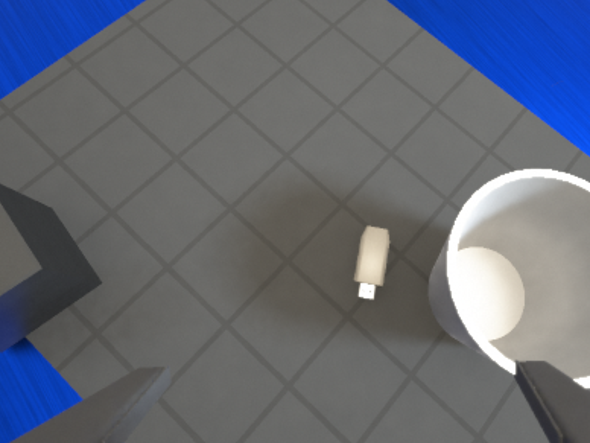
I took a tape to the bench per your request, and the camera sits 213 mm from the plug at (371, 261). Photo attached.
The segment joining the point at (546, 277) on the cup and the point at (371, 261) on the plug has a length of 84 mm.
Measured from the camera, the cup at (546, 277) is 185 mm away.
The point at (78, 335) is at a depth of 221 mm.
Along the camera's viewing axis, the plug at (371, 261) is 213 mm out.
